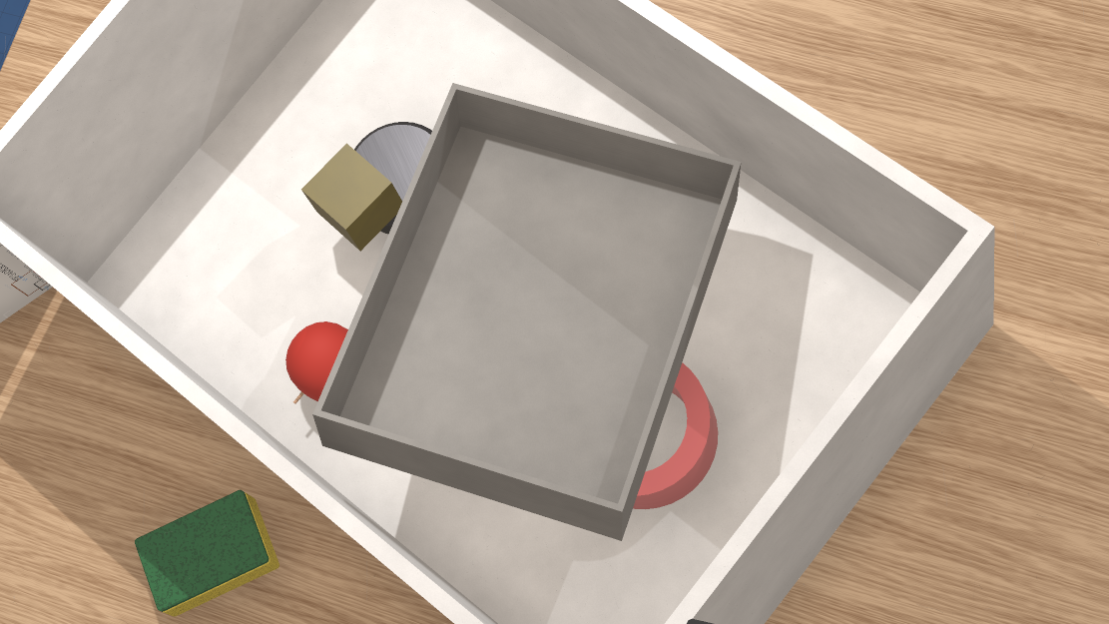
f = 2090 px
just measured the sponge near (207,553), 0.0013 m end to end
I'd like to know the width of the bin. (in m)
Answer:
0.23 m.
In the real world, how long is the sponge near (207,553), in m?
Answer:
0.0013 m can't be right. It looks like about 0.1 m.
